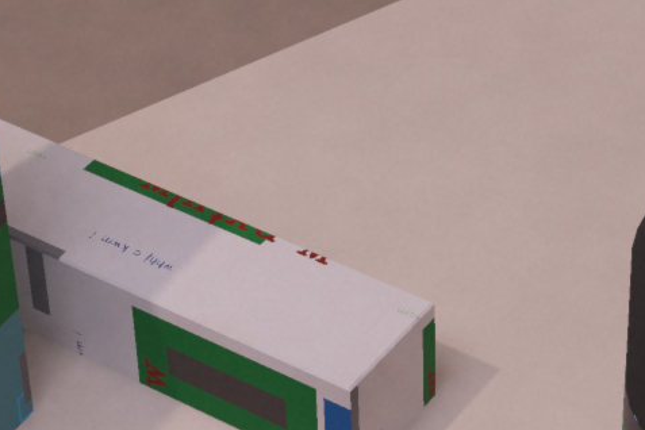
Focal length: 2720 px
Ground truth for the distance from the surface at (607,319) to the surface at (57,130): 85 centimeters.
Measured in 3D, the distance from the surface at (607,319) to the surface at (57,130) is 85 centimeters.
